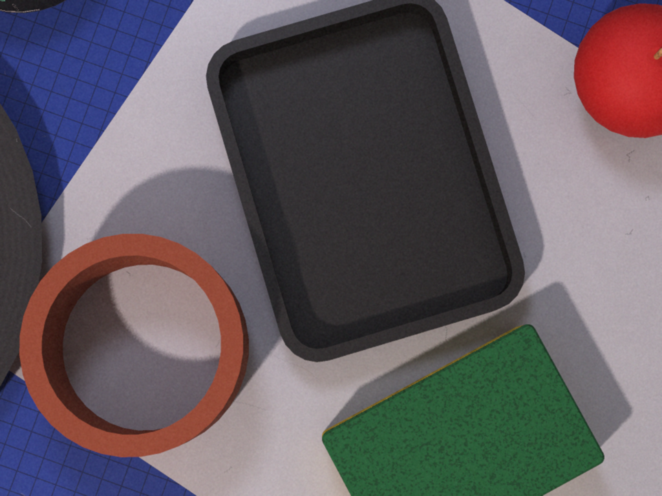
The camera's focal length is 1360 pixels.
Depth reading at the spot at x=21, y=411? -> about 24.5 inches
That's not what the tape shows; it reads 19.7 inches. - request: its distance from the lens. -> 19.7 inches
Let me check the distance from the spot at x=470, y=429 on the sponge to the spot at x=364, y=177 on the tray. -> about 4 inches
